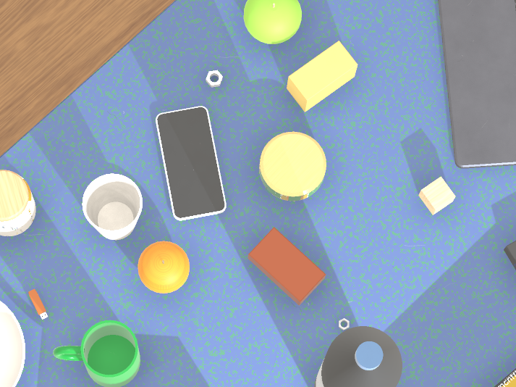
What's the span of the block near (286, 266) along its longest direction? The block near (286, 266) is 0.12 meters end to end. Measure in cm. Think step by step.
Real span ≈ 12.0 cm, as given
There's nothing to calculate: the length is 12.0 cm.
